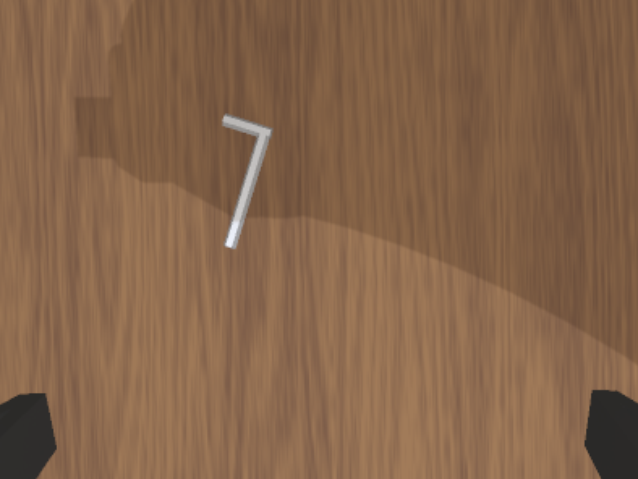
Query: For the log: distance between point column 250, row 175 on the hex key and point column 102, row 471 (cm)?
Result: About 14.4 centimetres apart.
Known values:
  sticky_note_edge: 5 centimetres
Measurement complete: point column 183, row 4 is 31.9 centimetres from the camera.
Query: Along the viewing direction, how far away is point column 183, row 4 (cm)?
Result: 31.9 centimetres, as you mentioned.
